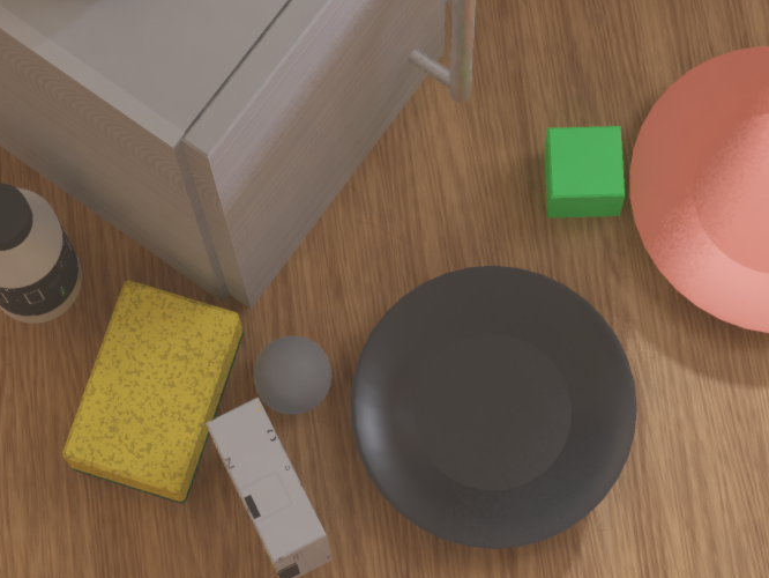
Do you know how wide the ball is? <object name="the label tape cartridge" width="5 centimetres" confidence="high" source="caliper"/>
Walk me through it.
Distance ~ 117.7 cm
Edge pixels: (255, 387), (328, 362)
Apparent span = sqrt((328 - 255)**2 + (387 - 362)**2) = 77 px
Focal length ~ 2340 px
Physical span = distance * apparent span / focal length = 117.7 * 77 / 2340 = 3.9 cm
